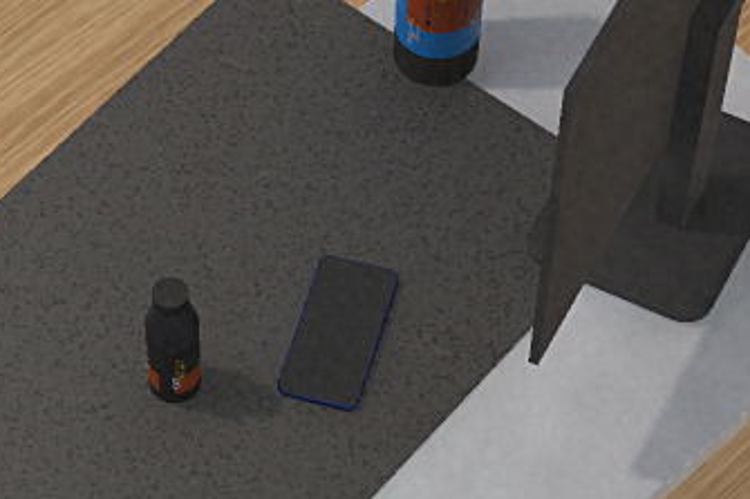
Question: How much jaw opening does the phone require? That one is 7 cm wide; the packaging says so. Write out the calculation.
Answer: Physical size ≈ 7.0 cm (as stated)
Answer: 7.0 cm
